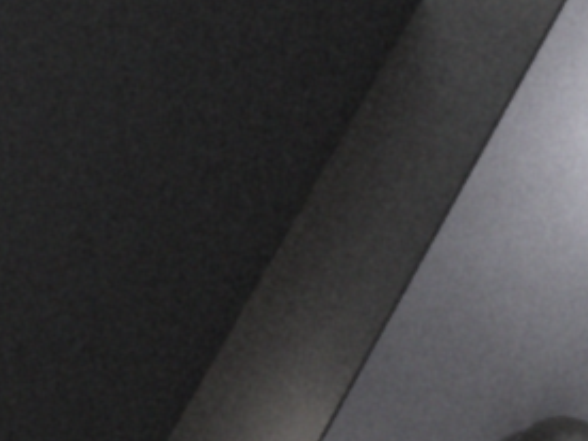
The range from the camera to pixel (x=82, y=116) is 43.8 cm.
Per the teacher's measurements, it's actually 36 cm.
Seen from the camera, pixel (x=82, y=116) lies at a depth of 36 cm.
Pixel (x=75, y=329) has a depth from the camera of 47.9 cm.
